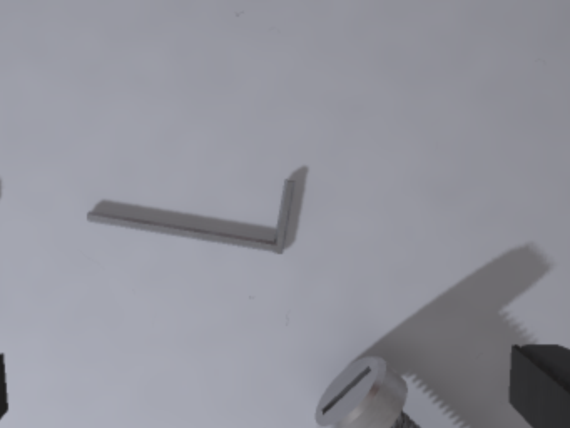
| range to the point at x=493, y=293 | 0.2 m |
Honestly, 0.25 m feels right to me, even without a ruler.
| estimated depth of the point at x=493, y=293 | 0.2 m |
